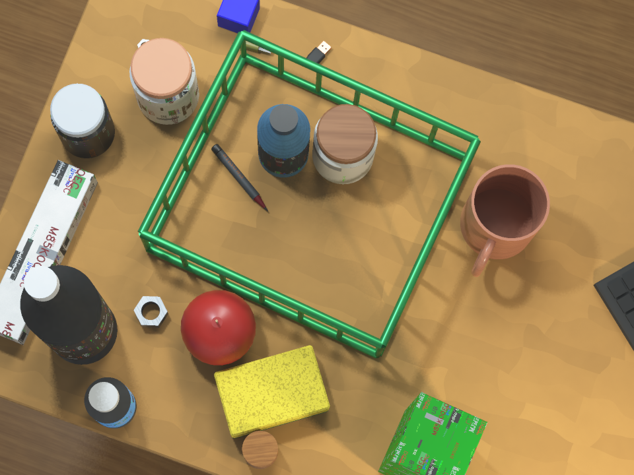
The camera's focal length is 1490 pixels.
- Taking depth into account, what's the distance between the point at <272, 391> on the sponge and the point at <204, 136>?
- 0.3 meters
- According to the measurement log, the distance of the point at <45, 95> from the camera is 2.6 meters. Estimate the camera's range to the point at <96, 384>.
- 1.53 meters
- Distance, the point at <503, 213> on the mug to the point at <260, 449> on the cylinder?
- 0.38 meters
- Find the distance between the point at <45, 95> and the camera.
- 2.6 meters
